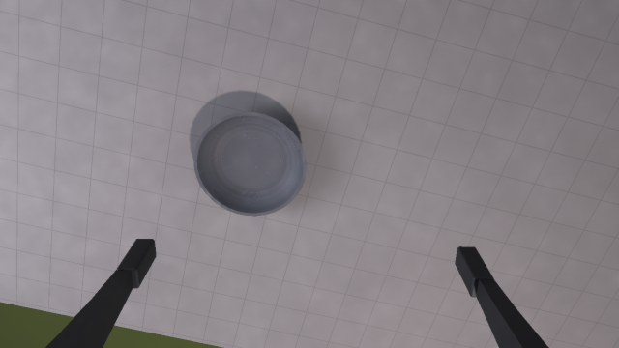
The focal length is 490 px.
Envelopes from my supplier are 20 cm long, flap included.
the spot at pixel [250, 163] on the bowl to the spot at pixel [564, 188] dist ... 30 cm
